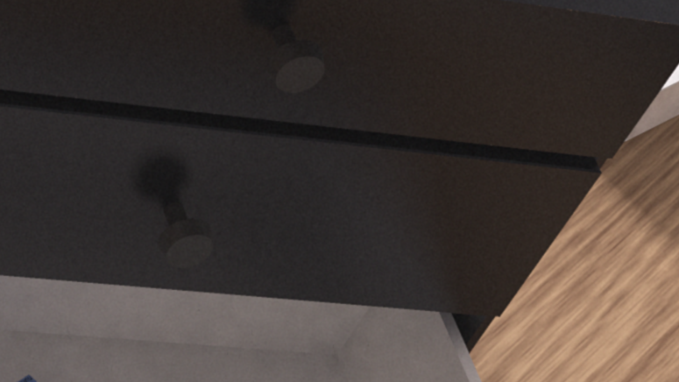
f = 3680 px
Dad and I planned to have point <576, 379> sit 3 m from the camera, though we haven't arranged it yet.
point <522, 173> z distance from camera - 1.9 m
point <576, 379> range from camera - 2.2 m
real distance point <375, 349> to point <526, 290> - 0.2 m
